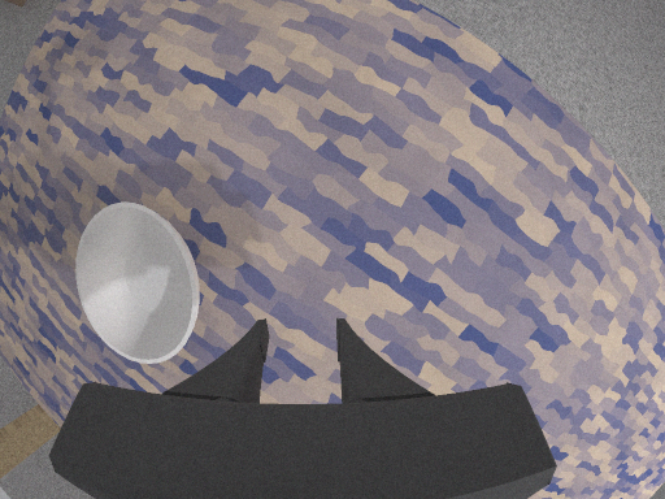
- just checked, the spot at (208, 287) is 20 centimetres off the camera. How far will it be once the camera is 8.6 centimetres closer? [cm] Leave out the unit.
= 11.4
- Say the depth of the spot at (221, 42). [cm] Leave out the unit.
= 18
